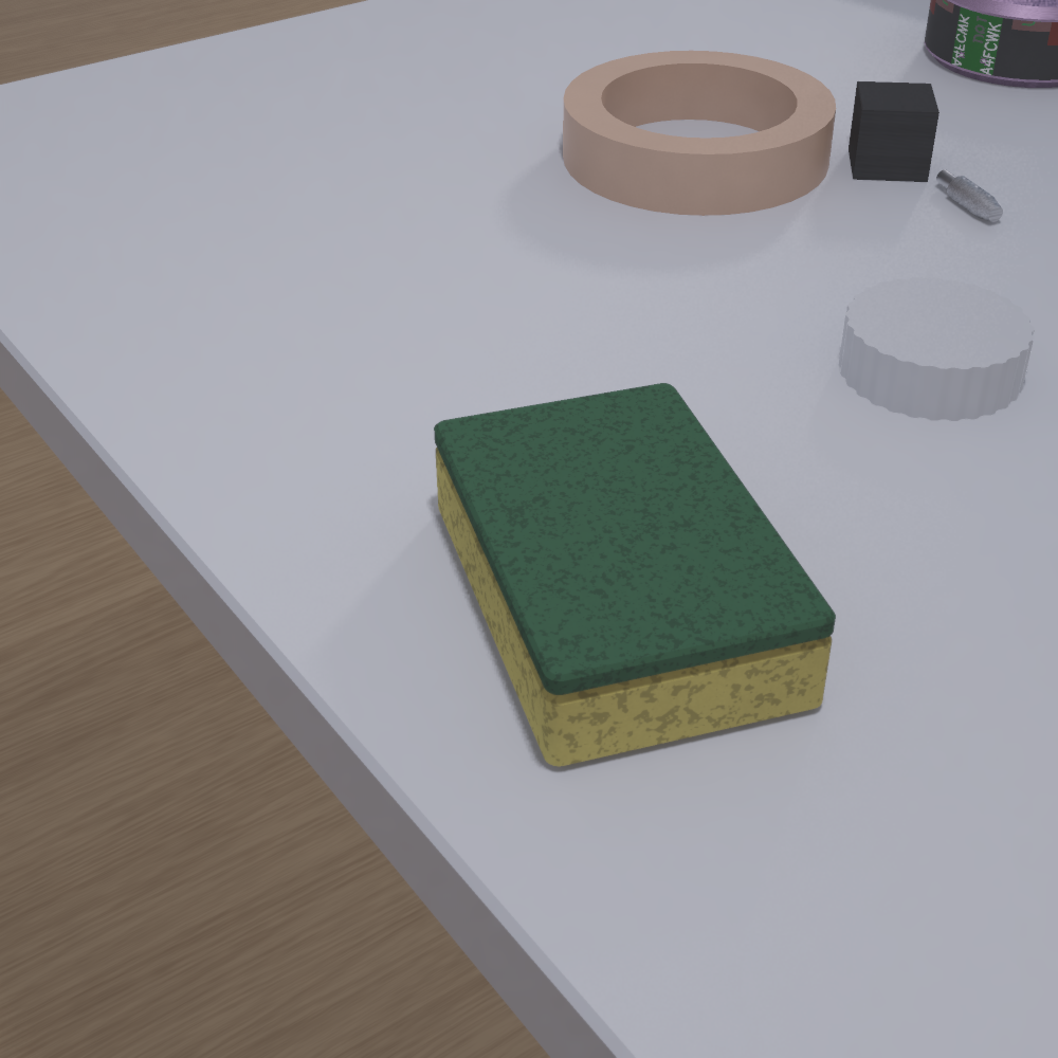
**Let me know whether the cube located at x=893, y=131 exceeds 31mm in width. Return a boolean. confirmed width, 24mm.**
false

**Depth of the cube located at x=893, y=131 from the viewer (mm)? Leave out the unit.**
425

